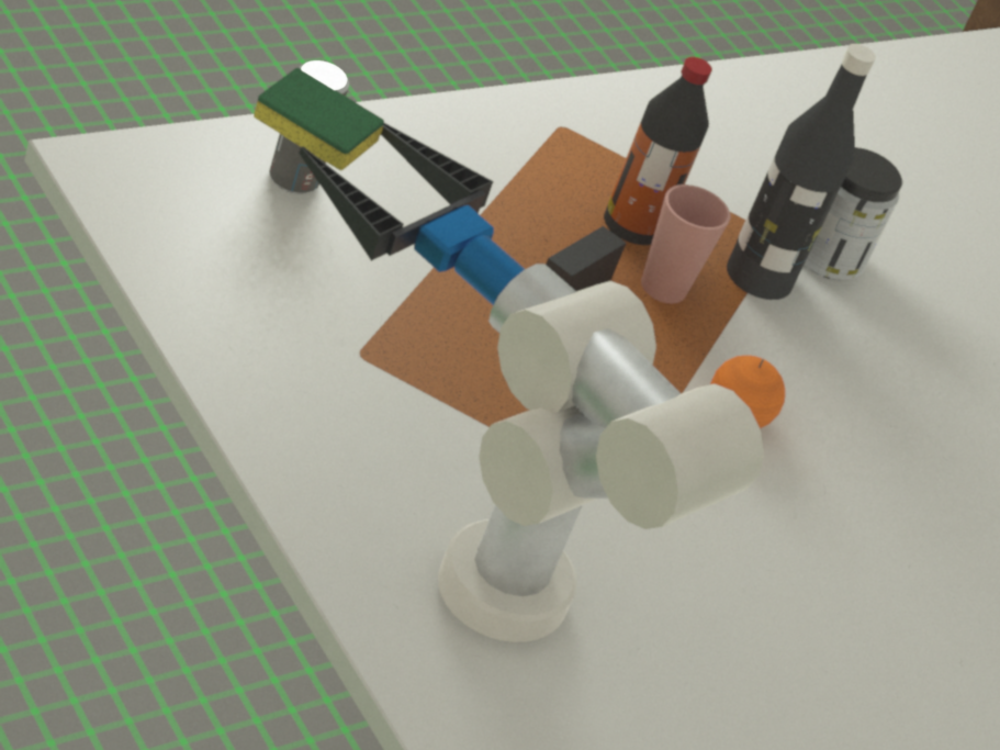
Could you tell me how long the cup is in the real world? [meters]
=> 0.12m
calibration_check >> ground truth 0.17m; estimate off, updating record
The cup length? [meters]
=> 0.17m
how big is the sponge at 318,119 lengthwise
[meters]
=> 0.14m
